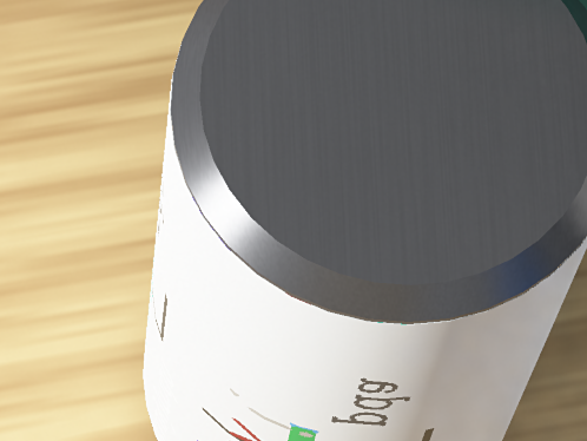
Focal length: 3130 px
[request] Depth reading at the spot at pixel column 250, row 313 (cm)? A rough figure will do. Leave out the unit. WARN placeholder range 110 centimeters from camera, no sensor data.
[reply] 46
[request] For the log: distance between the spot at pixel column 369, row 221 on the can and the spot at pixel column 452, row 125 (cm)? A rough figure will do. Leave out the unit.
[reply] 2
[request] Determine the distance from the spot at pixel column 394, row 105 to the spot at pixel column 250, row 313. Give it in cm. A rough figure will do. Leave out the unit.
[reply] 4
